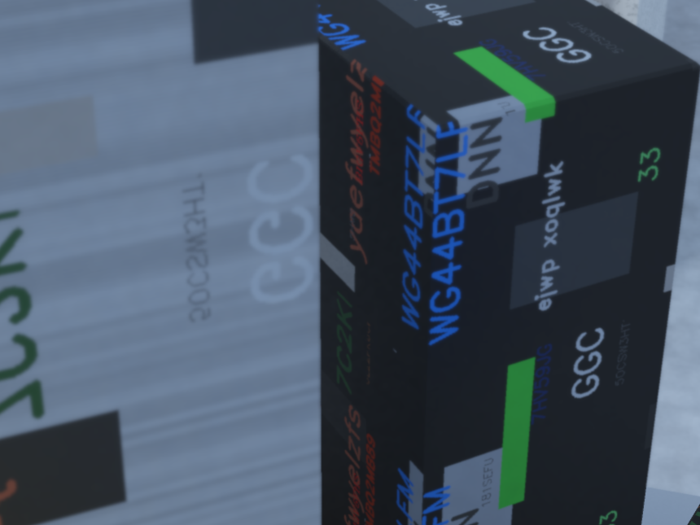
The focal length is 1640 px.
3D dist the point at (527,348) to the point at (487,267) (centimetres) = 2.6
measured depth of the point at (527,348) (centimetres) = 35
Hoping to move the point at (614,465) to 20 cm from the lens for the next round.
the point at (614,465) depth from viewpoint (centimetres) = 38.4
